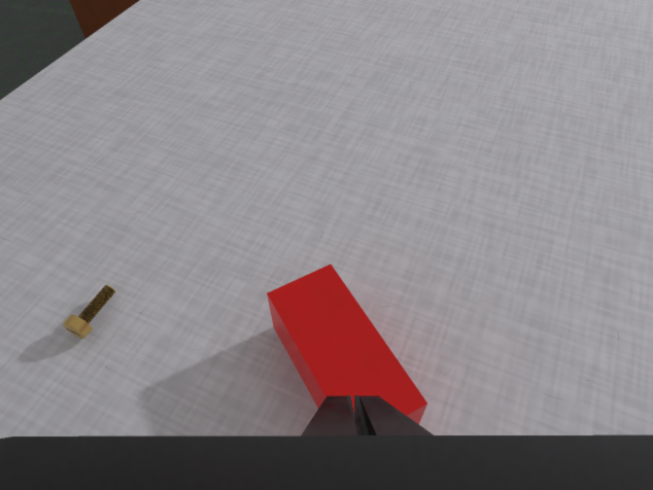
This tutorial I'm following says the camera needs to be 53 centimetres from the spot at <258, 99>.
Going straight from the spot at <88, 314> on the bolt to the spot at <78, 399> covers 4.9 centimetres.
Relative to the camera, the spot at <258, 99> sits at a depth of 43.6 centimetres.
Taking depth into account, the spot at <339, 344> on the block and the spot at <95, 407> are 13.9 centimetres apart.
